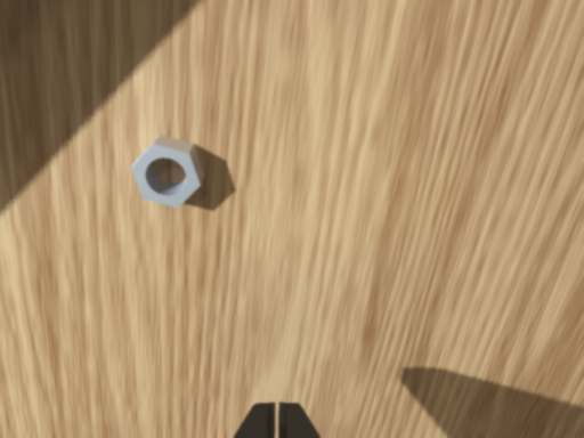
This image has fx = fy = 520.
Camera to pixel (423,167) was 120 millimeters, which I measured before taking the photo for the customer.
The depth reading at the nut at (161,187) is 117 millimeters.
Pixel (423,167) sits 120 millimeters from the camera.
